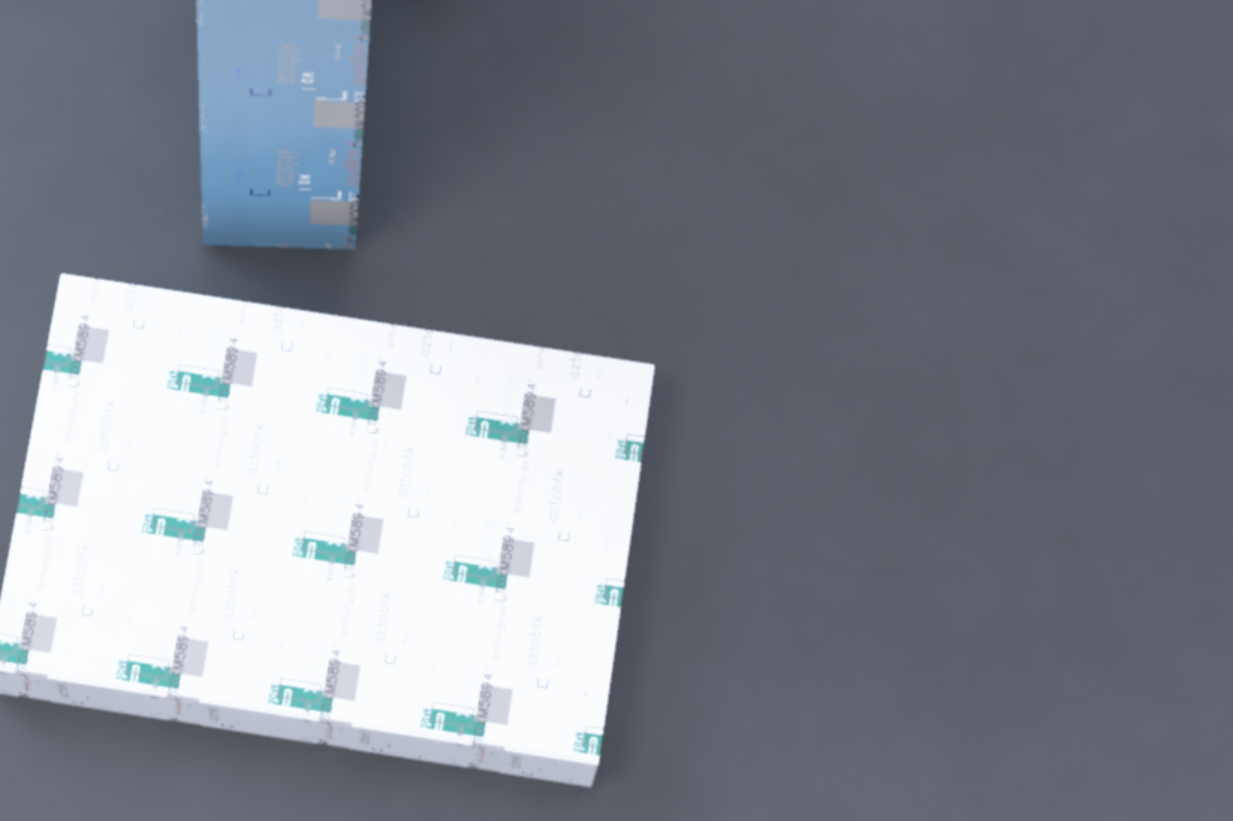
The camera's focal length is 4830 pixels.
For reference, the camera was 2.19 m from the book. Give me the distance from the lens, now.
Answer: 2.19 m.
